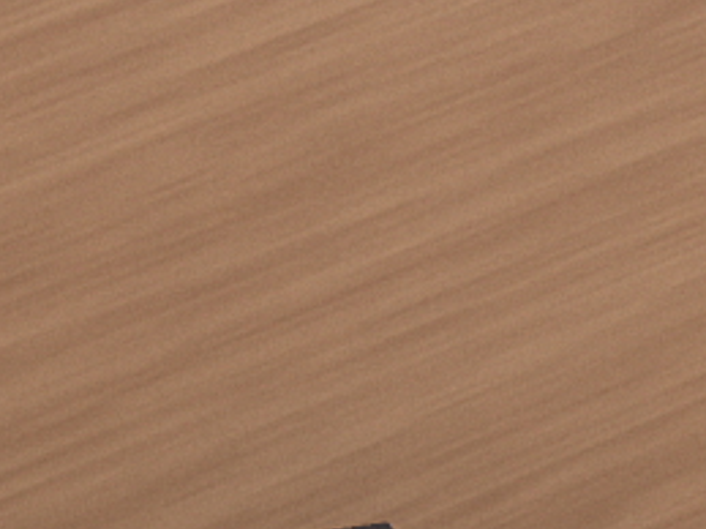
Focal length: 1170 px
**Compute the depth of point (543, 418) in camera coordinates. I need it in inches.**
5.1

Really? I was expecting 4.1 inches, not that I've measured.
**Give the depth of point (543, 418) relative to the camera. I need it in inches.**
5.1

